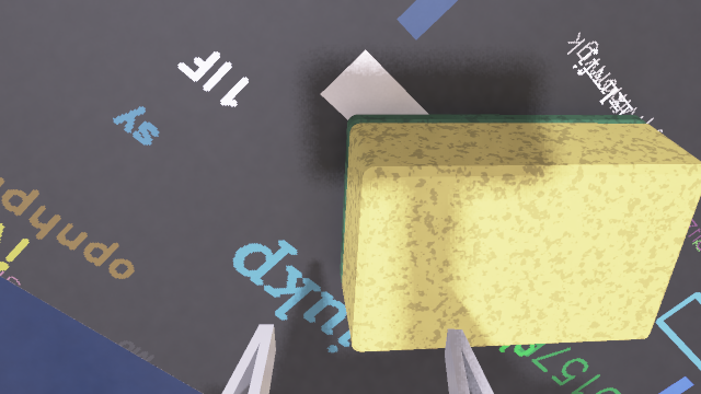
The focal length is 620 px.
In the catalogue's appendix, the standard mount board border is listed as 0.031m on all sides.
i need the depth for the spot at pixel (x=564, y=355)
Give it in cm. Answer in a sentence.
The spot at pixel (x=564, y=355) sits 24.5 cm from the camera.
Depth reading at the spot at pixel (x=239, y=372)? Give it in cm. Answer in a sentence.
Measured from the camera, the spot at pixel (x=239, y=372) is 11.7 cm away.
